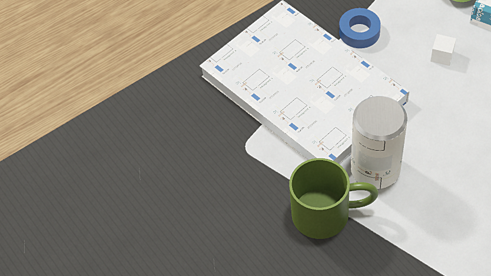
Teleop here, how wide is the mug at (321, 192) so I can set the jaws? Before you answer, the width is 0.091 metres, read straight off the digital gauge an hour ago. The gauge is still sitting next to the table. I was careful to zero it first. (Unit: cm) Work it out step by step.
Physical size = 9.1 cm (as stated)
So the width is 9.1 cm.
